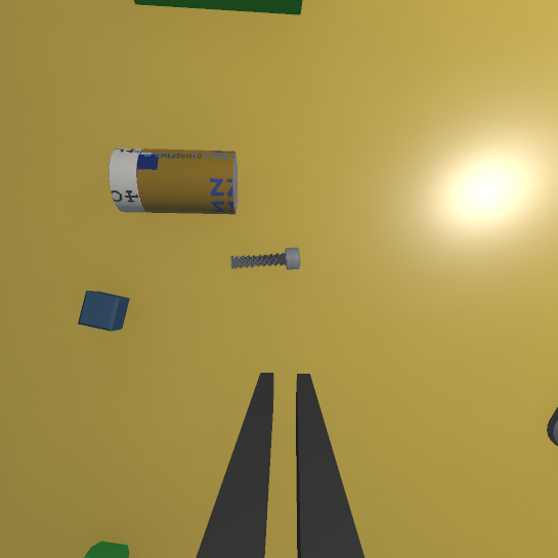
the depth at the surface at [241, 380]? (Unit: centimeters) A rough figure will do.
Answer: 21 cm
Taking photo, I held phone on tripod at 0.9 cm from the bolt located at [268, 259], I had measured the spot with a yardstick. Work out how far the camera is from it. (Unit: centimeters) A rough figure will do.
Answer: About 21 cm, going by the photo. Is 0.9 cm a typo?
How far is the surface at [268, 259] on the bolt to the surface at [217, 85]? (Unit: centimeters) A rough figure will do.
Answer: 11 cm
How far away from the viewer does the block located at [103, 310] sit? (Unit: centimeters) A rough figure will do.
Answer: 19 cm
